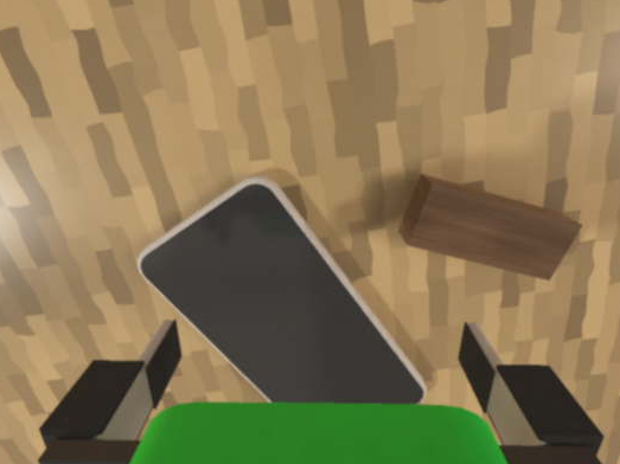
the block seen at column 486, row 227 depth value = 16 centimetres
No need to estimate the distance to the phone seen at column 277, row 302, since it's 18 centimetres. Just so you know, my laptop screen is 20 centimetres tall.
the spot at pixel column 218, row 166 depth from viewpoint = 16 centimetres
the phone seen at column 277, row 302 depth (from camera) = 18 centimetres
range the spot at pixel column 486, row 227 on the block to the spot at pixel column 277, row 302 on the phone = 10 centimetres
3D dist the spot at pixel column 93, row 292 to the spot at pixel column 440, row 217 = 17 centimetres
